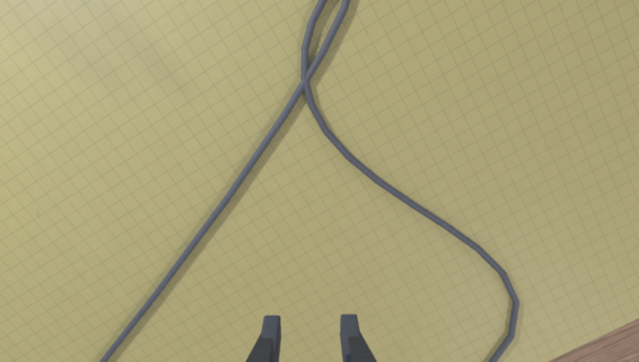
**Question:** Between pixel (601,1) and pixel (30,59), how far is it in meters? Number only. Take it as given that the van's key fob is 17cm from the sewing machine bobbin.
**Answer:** 0.292

